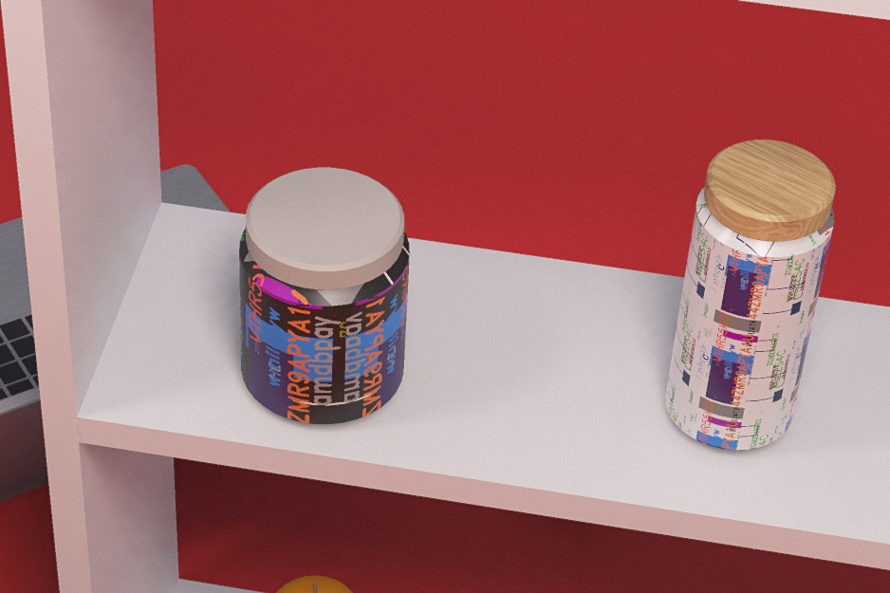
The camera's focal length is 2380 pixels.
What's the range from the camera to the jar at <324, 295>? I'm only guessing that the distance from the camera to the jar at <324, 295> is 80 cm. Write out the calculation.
Real size ≈ 7.7 cm
Edge pixels: (240, 296), (407, 296)
Size in the image = 407 - 240 = 167 px
Depth = focal length * real size / size in the image = 2380 * 7.7 / 167 = 109.7 cm
